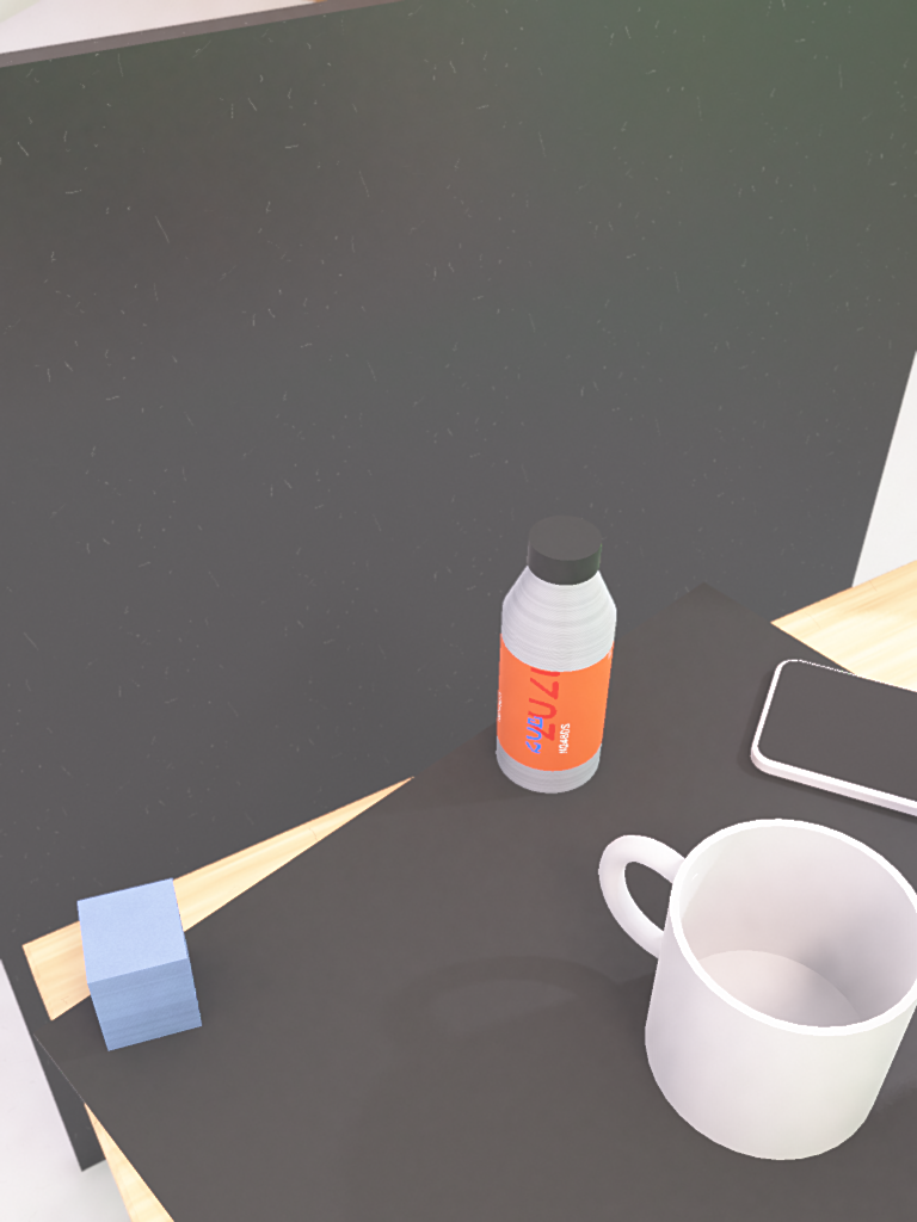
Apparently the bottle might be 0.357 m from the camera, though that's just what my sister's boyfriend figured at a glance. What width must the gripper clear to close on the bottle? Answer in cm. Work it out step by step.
Distance from the camera ≈ 55.8 cm
Opposite edges: (500, 650), (610, 658)
Size in pixels = √((610 - 500)² + (658 - 650)²) = 110 px
Focal length ≈ 1300 px
Physical size = distance from the camera × size in pixels / focal length = 55.8 × 110 / 1300 = 4.7 cm
